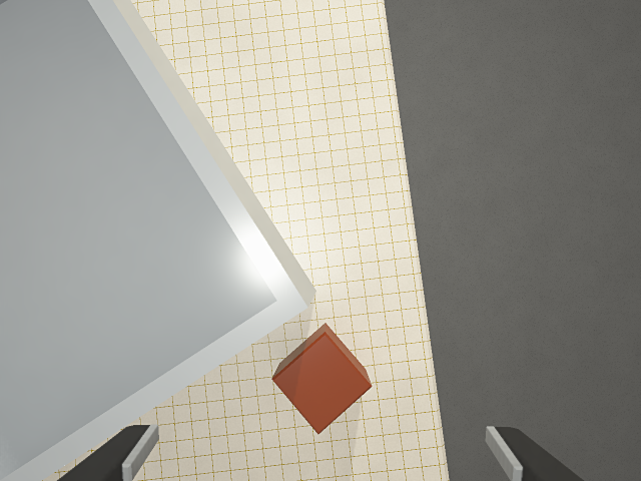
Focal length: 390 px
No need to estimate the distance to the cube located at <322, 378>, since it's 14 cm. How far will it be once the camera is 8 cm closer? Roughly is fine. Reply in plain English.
It works out to 6 cm.
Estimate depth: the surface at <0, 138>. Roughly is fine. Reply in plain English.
Depth: 17 cm.
